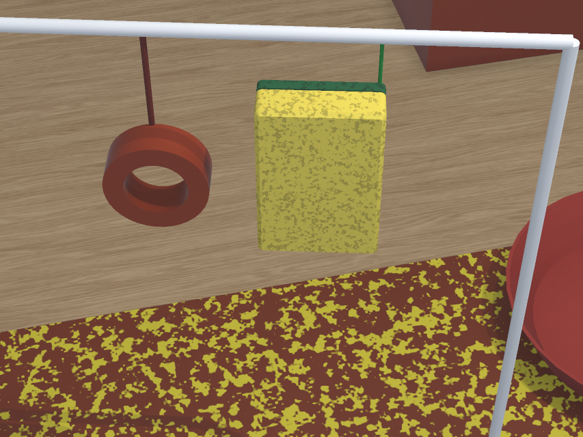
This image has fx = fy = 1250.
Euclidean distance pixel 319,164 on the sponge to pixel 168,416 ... 0.42 m
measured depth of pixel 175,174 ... 2.386 m
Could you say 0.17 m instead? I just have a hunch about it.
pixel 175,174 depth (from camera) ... 2.386 m
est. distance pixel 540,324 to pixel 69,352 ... 0.381 m
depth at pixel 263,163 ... 0.593 m
